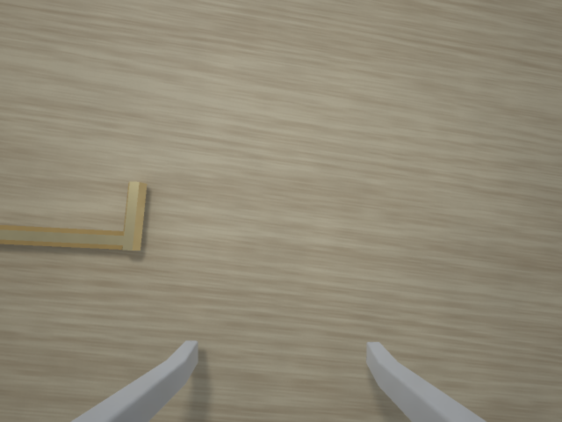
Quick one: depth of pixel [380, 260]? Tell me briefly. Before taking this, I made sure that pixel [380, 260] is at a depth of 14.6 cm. 14.6 cm from the camera.
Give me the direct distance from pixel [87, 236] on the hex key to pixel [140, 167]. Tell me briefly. 3.9 cm
